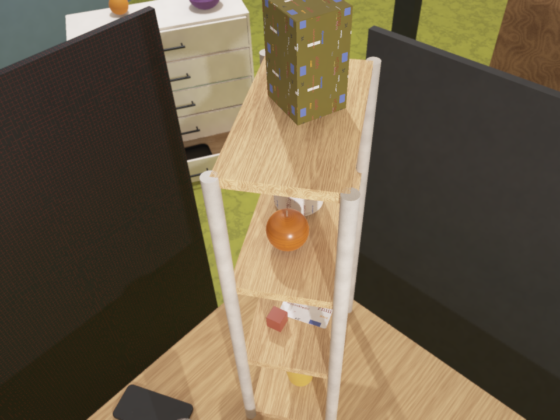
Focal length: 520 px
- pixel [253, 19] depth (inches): 145.4
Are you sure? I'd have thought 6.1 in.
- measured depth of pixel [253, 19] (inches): 145.4
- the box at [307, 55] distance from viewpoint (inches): 21.7
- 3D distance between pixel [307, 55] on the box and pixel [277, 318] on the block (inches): 18
